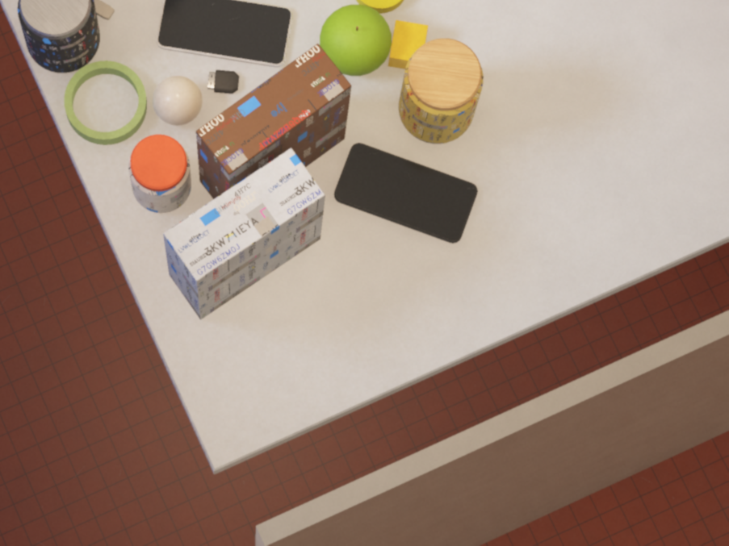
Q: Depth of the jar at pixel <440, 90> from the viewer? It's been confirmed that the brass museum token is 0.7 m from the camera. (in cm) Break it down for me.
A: Physical size ≈ 8.5 cm
Edges: (402, 83), (478, 98)
Apparent size = √((478 − 402)² + (98 − 83)²) = 77 px
Focal length ≈ 2540 px
Depth = focal length × physical size ÷ apparent size = 2540 × 8.5 ÷ 77 = 280.4 cm
